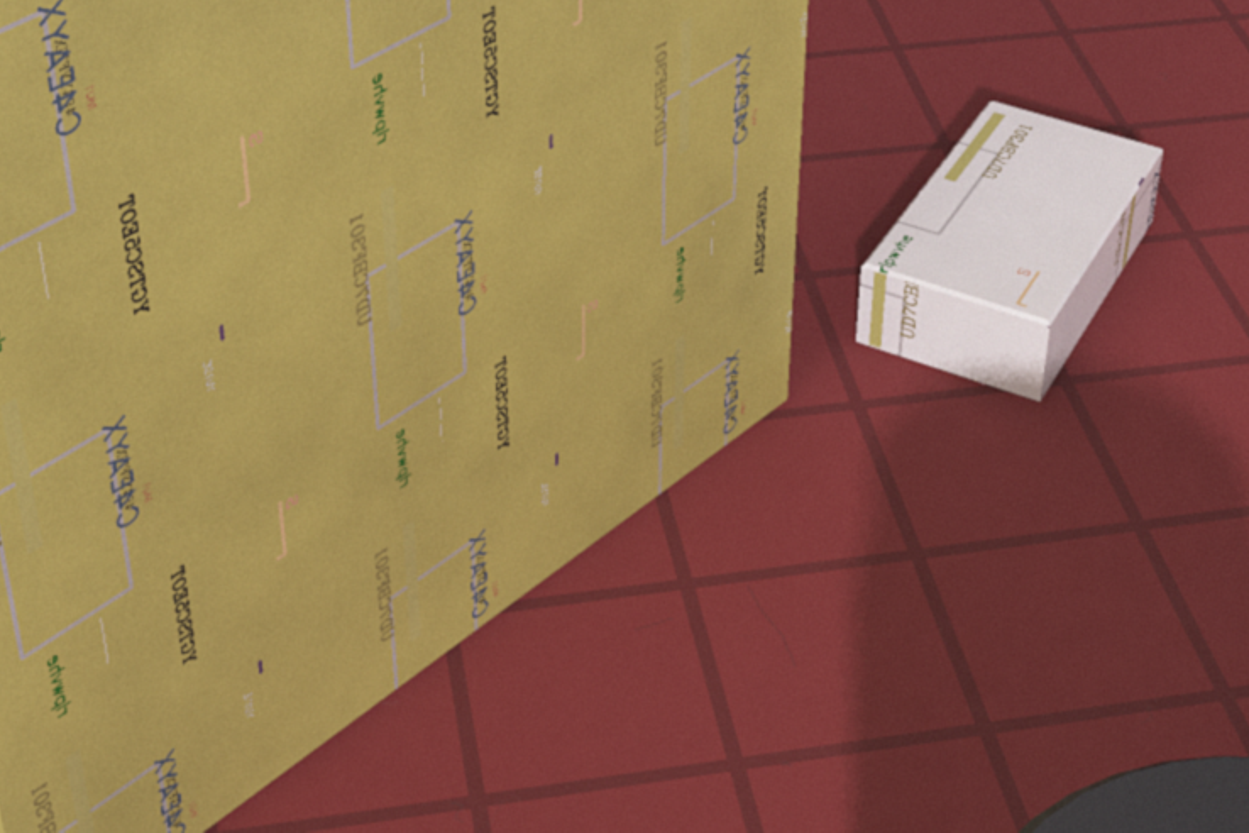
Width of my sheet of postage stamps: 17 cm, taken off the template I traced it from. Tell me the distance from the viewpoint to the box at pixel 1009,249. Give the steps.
Physical size ≈ 4.8 cm
Opposite edges: (921, 190), (1101, 302)
Apparent size = √((1101 - 921)² + (302 - 190)²) = 212 px
Focal length ≈ 2440 px
Distance from the camera = focal length · physical size / apparent size = 2440 · 4.8 / 212 = 55.2 cm
